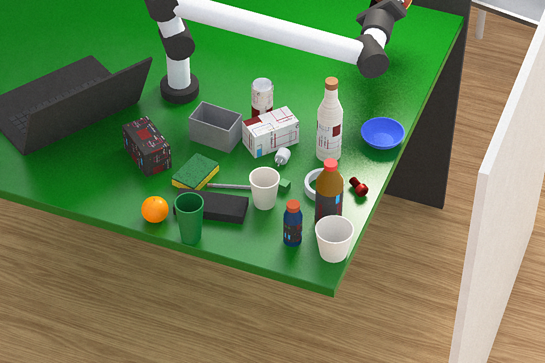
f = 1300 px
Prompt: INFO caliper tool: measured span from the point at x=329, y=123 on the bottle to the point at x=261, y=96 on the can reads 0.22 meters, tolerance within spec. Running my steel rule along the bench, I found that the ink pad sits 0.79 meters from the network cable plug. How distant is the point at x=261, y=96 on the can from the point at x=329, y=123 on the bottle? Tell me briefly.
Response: 0.22 meters

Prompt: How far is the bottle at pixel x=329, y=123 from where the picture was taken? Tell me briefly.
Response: 3.49 meters.

